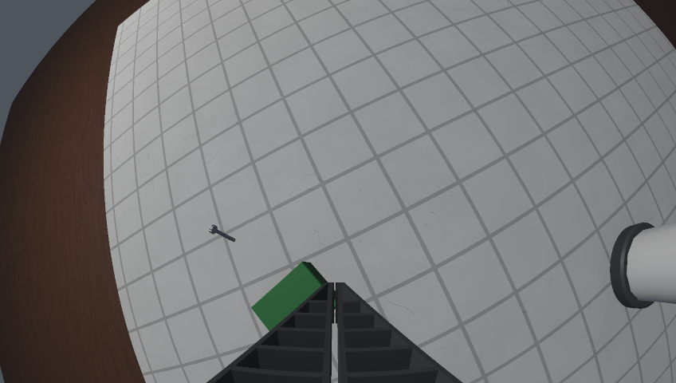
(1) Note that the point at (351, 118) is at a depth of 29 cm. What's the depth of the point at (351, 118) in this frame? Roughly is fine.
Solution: The depth is 29 cm.
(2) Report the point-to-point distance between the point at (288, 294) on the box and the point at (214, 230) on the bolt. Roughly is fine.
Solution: Straight line: 11 cm.
